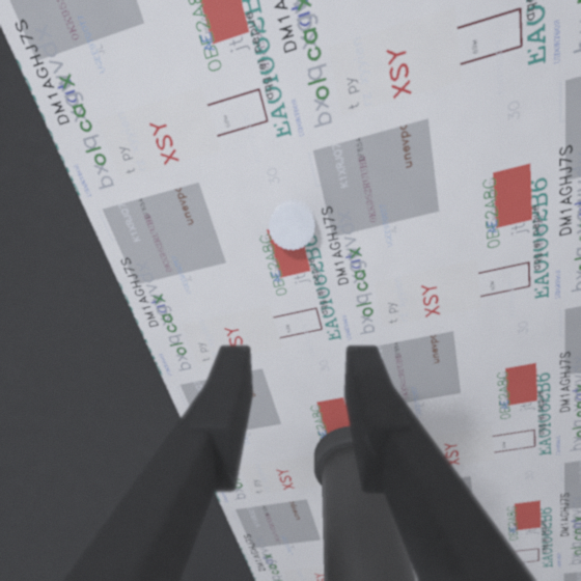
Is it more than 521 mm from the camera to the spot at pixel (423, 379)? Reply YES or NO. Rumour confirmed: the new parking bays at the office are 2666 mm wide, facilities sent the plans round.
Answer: NO
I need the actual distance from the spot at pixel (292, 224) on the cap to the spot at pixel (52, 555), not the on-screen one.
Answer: Looks like 1993 mm.
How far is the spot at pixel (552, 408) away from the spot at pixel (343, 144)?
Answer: ~338 mm
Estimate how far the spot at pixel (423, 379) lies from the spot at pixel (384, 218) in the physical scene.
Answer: It's about 171 mm.
